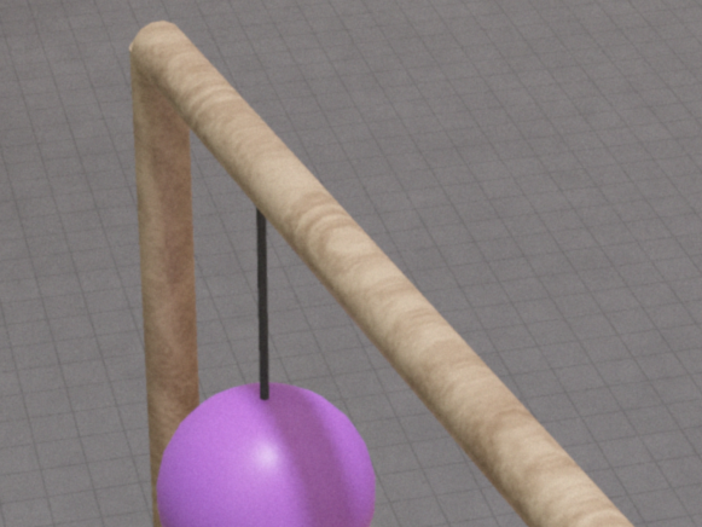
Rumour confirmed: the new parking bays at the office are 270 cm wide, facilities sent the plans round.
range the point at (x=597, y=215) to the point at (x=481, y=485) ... 56 cm
